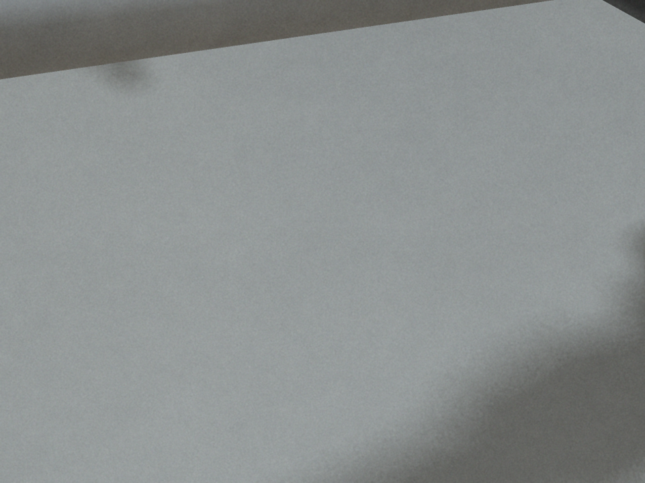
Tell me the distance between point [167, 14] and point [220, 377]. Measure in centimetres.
31.6 cm
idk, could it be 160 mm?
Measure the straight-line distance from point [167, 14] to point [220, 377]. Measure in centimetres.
31.6 cm
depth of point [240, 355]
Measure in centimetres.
85.9 cm
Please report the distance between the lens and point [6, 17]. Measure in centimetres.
52 cm
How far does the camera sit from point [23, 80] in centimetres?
101.3 cm
